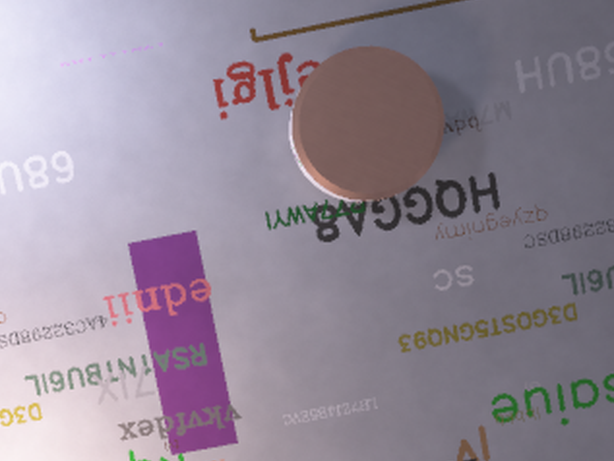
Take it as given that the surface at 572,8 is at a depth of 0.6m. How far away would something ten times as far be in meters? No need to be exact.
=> 6
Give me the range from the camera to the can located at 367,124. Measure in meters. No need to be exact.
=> 0.55
